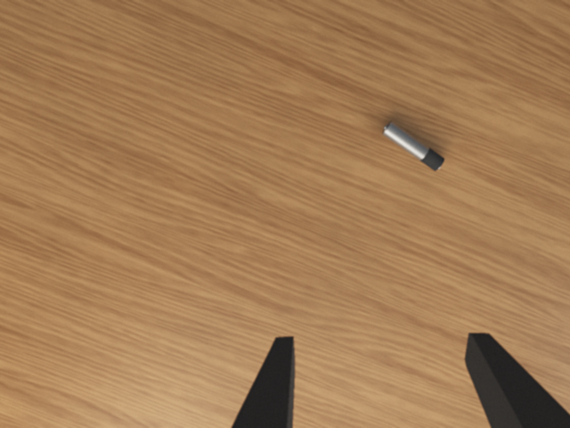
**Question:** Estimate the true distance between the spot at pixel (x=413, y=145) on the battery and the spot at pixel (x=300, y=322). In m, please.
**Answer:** ~0.15 m

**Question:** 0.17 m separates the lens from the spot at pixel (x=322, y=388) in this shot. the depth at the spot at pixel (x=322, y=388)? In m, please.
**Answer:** 0.17 m.

